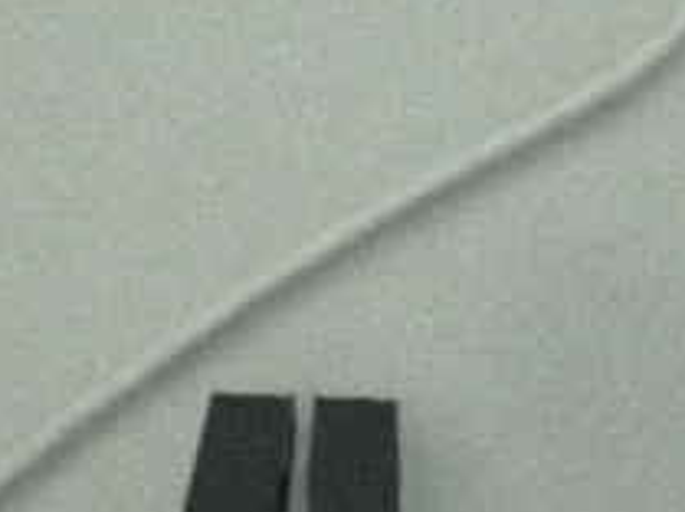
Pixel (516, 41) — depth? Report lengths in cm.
15.7cm
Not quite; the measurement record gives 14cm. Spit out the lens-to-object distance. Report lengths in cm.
14cm
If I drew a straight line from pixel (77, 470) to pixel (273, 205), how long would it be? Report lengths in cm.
4.9cm
